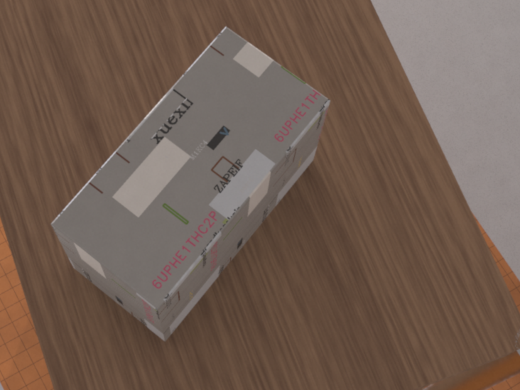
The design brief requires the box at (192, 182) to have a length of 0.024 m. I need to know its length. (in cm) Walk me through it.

Depth ≈ 47.3 cm
Edge pixels: (102, 290), (283, 67)
Span in pixels = √((283 - 102)² + (290 - 67)²) = 287 px
Focal length ≈ 990 px
Real span = depth · span in pixels / focal length = 47.3 · 287 / 990 = 13.7 cm
